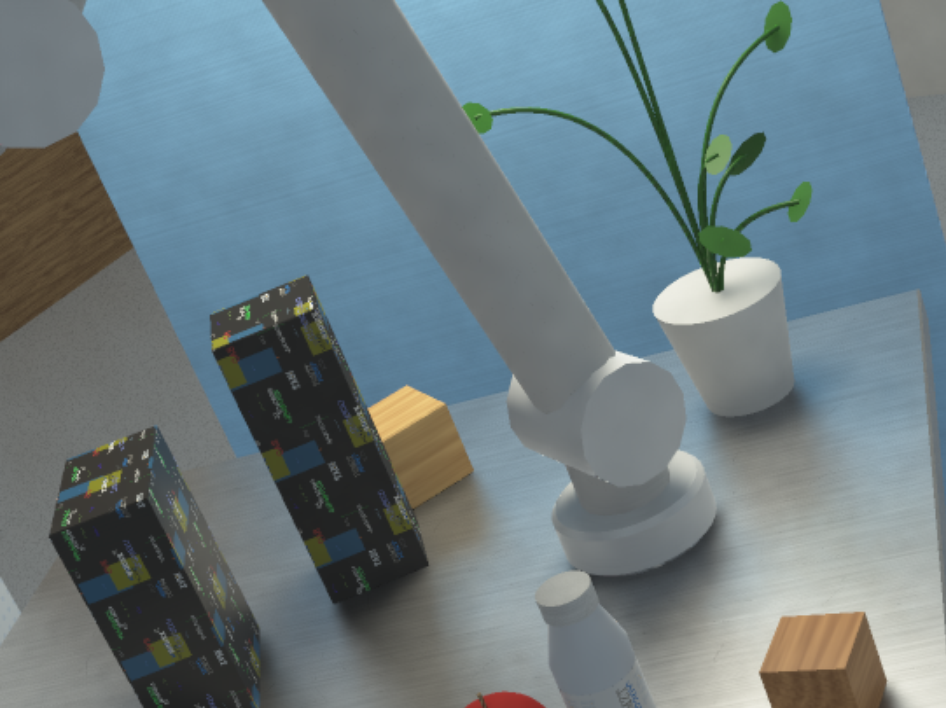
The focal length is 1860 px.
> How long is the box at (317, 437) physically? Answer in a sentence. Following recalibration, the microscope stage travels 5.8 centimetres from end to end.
It measures roughly 21.4 centimetres.
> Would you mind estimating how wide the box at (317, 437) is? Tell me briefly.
Somewhere near 7.4 centimetres.
